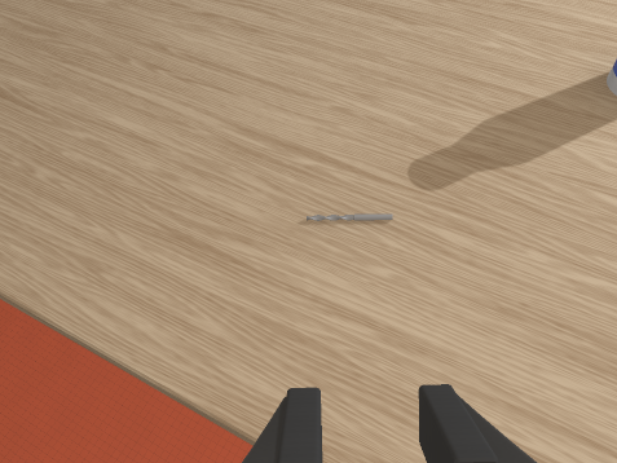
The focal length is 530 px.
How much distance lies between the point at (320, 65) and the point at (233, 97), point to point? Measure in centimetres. approximately 9.6 cm
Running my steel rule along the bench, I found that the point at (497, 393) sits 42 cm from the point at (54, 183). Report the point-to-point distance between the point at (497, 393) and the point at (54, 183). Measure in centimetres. 42 cm
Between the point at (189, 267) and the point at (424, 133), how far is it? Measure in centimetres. approximately 25.1 cm
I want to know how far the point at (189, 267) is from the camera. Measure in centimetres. approximately 43.6 cm
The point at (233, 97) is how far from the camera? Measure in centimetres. approximately 54.3 cm
